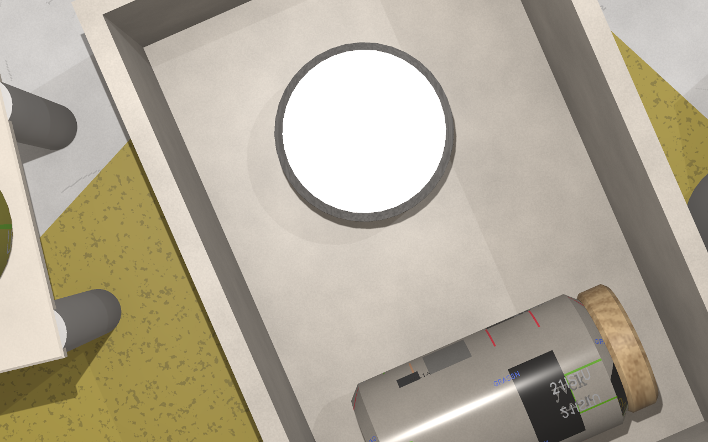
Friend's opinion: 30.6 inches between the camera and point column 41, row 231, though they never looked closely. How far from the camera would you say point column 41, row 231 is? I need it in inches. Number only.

28.6

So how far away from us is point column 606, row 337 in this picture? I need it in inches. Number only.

25.9

